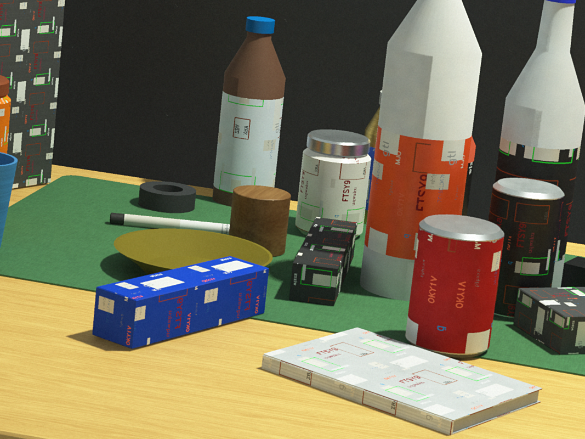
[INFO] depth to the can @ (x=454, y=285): 1.82 meters
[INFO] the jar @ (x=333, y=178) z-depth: 2.16 meters
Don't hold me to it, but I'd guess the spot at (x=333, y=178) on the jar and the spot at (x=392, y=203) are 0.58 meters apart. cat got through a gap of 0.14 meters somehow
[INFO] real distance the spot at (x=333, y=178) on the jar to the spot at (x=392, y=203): 0.19 meters
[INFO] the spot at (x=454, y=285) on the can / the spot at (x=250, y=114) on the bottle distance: 0.5 meters
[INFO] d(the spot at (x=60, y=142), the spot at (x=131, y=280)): 0.95 meters
